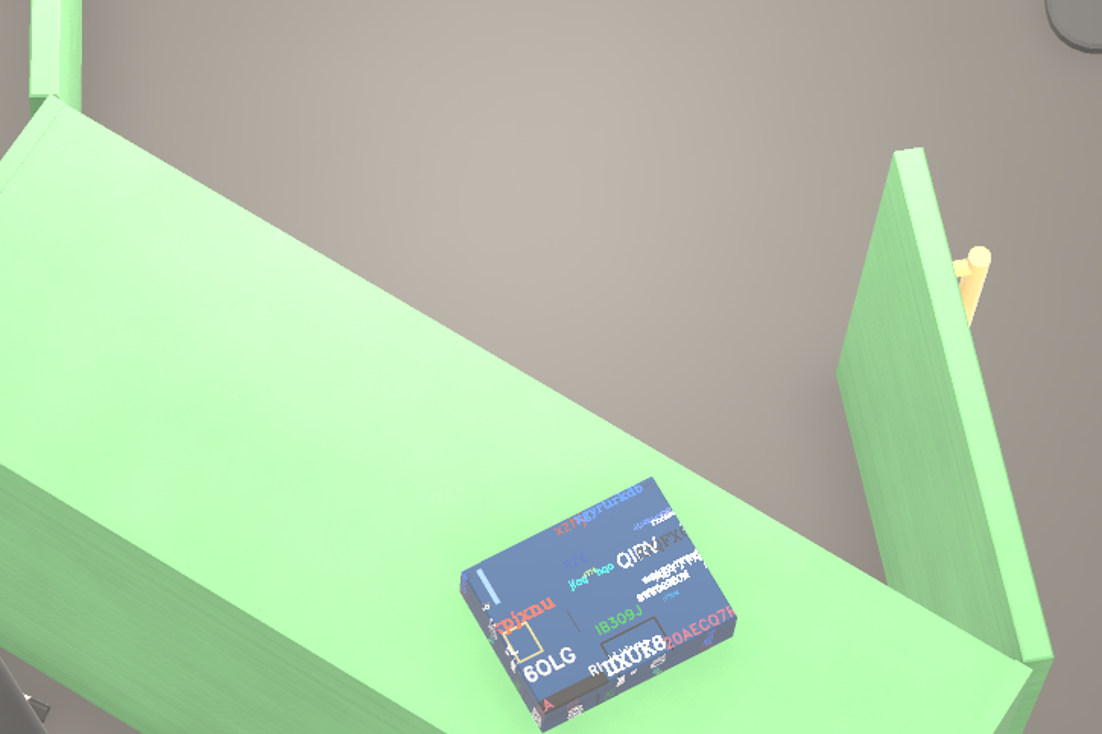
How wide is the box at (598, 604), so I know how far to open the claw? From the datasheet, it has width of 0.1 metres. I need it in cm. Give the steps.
Physical span = 10.0 cm (your figure)
No estimate is needed, so the answer is 10.0 cm.
